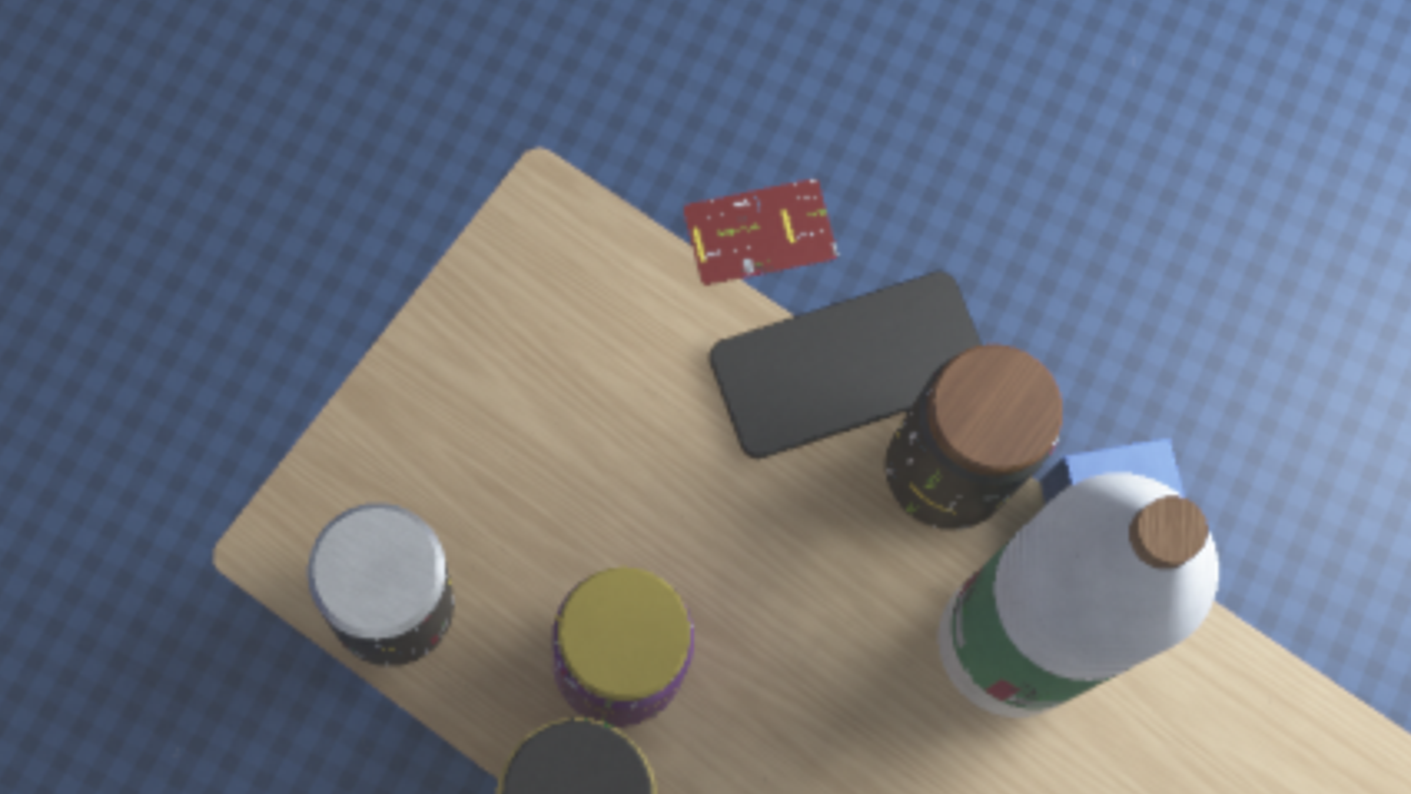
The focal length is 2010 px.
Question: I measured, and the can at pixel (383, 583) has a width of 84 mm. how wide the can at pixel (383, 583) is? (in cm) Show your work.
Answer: Physical size ≈ 8.4 cm (given)
There's nothing to calculate: the width is 8.4 cm.
